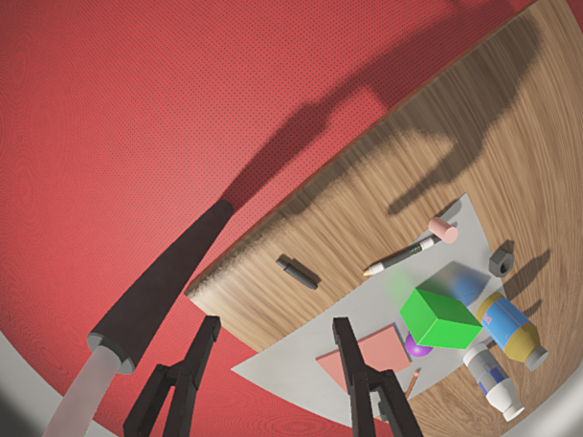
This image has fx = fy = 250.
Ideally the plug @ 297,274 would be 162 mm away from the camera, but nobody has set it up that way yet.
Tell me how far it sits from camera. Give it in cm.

about 22.5 centimeters

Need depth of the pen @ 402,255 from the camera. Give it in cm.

about 22.1 centimeters

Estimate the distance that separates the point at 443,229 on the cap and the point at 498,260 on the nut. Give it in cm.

about 11.9 centimeters

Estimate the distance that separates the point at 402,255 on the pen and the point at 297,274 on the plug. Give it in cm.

about 10.3 centimeters

